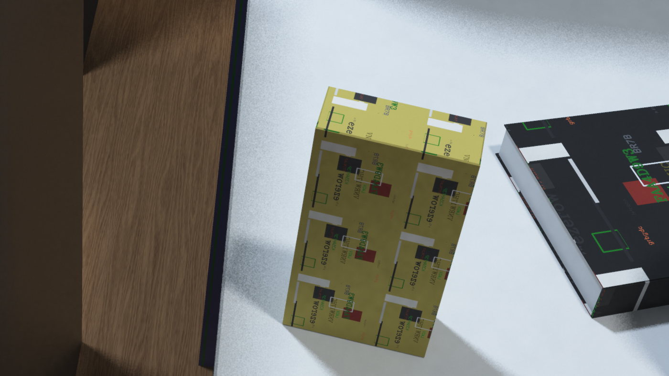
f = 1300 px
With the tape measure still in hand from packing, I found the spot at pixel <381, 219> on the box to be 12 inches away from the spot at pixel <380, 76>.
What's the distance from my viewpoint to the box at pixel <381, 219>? 30.6 inches
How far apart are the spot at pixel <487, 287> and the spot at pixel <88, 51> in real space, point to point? 47.8 inches
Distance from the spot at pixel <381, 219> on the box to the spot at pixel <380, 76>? 12 inches
